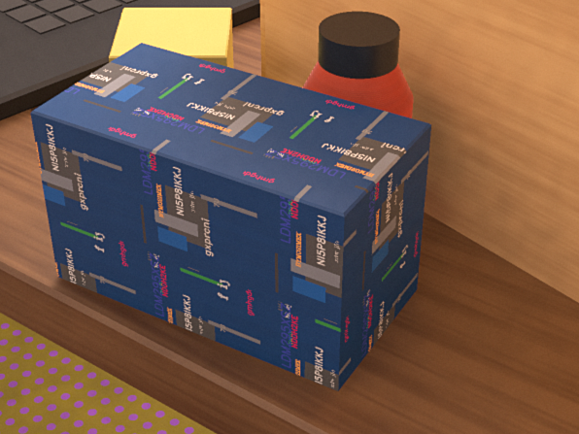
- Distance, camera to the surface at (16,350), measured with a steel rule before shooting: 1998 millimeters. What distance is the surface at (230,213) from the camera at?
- 429 millimeters
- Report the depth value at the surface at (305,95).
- 473 millimeters
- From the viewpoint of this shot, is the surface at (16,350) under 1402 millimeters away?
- no
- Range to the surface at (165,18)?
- 609 millimeters
